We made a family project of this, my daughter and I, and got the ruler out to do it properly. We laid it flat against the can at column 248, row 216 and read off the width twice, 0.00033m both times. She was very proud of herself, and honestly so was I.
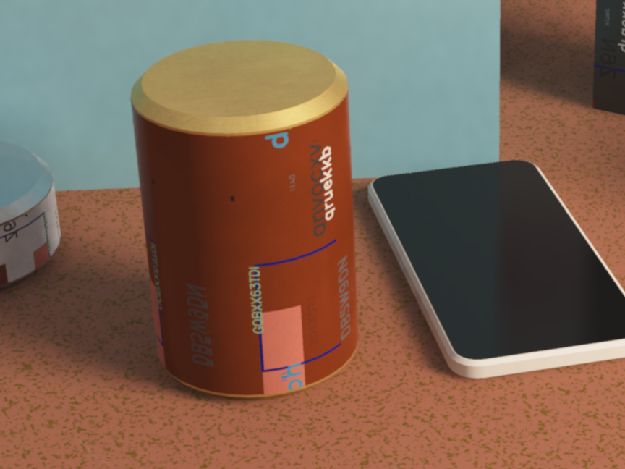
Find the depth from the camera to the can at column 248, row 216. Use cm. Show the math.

0.00033m can't be right, so I'll go by the picture.
Real span ~ 7.2 cm
Opposite edges: (145, 231), (352, 209)
Span in pixels = sqrt((352 - 145)**2 + (231 - 209)**2) = 208 px
Focal length ~ 1780 px
Distance = focal length * real span / span in pixels = 1780 * 7.2 / 208 = 61.6 cm
